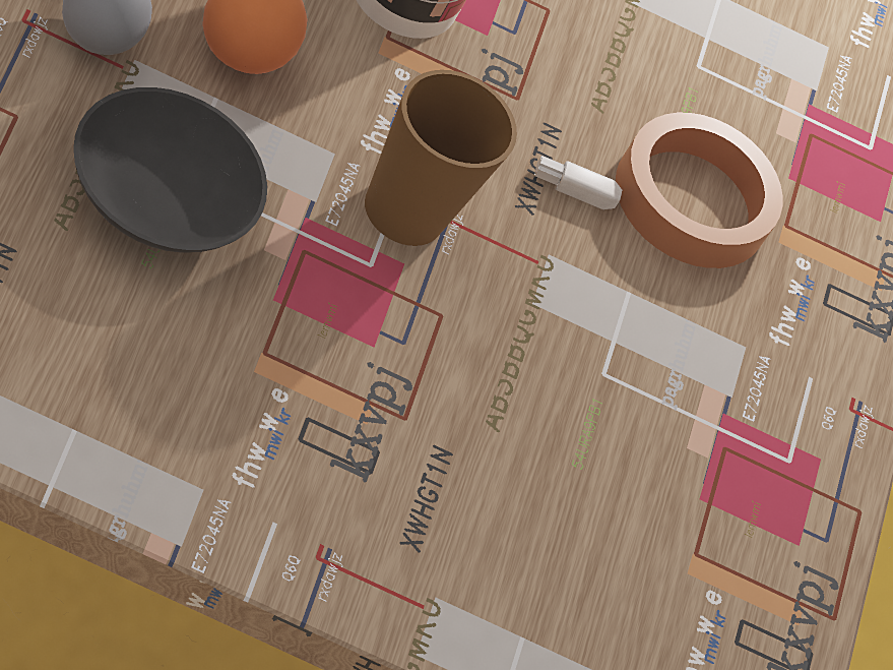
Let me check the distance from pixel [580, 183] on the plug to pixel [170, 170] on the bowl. ~0.26 m
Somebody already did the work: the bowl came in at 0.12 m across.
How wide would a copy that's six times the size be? That comes to 0.72 m.
